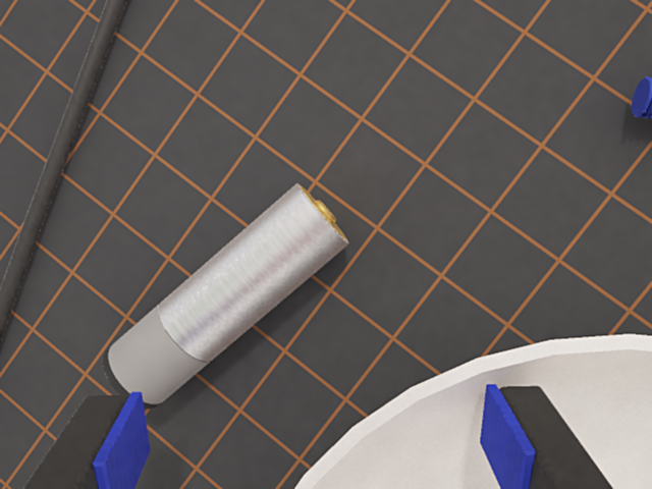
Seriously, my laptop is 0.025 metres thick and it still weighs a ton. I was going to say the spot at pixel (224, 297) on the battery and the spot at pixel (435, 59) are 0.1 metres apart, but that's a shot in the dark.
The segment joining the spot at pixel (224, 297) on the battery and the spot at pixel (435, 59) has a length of 0.09 metres.
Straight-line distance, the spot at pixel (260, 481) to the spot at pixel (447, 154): 0.11 metres.
